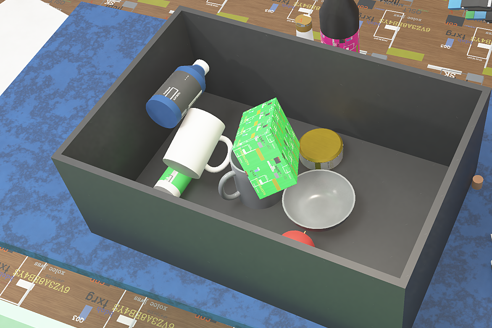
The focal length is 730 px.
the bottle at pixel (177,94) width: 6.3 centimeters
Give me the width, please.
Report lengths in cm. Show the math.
Actual span = 6.3 cm (as stated)
So the width is 6.3 cm.
